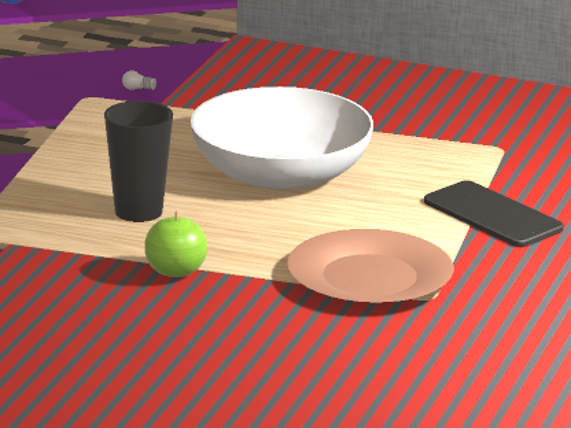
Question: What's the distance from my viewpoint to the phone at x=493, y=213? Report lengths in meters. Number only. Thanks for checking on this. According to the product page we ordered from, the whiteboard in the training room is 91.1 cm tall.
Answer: 2.89

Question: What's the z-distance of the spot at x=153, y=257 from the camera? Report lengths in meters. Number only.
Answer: 2.73

